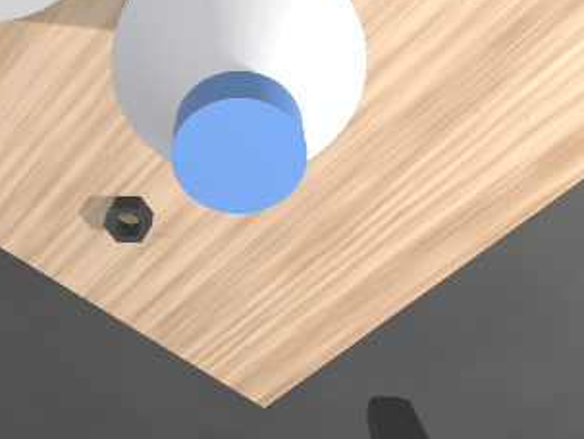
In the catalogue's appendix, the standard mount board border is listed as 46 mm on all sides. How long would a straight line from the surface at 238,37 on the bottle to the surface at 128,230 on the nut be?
roughly 189 mm

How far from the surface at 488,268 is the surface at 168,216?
roughly 155 mm

